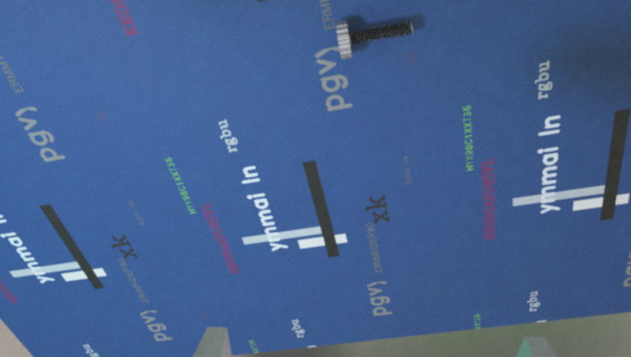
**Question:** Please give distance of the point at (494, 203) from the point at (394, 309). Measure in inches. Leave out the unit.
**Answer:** 4.7

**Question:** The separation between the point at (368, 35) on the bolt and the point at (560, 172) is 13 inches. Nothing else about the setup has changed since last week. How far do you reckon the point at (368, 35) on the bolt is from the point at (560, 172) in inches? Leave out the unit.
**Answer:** 13

